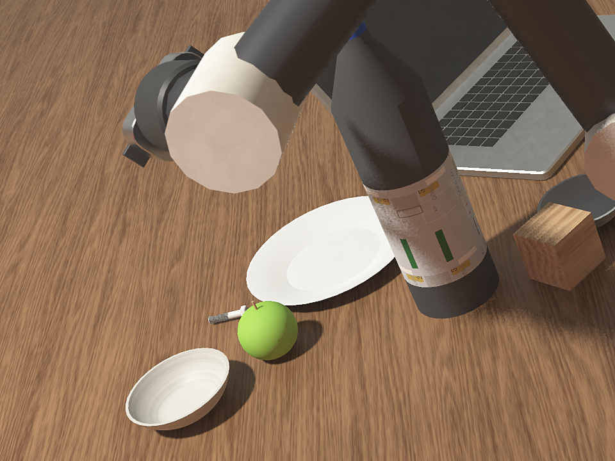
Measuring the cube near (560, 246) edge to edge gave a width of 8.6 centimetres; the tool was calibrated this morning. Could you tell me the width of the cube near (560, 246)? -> 8.6 centimetres
